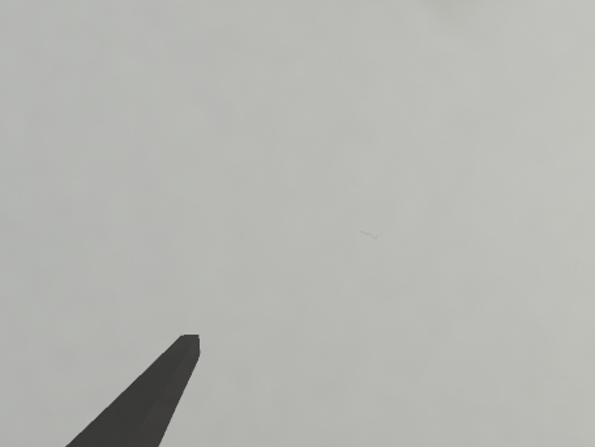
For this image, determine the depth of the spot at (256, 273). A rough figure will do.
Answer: Around 30 centimeters
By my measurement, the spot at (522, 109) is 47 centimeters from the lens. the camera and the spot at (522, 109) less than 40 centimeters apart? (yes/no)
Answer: No
